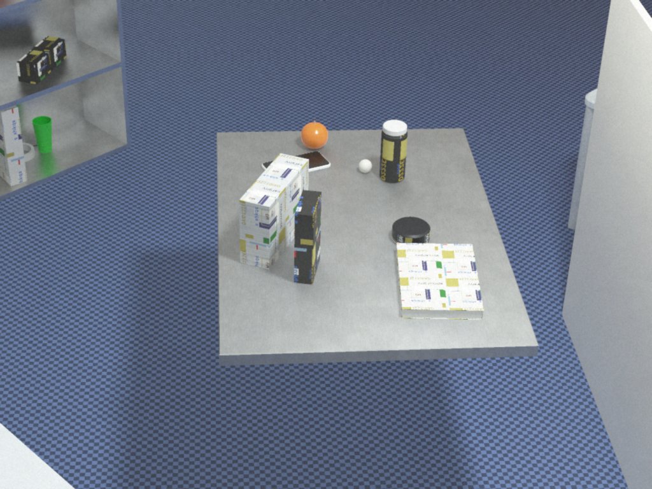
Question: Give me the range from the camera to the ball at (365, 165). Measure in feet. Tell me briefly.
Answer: 10 ft or so.

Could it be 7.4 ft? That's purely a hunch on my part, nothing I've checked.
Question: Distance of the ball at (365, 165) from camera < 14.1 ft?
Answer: yep

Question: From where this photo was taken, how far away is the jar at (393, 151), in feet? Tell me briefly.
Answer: It's 9.8 ft away.

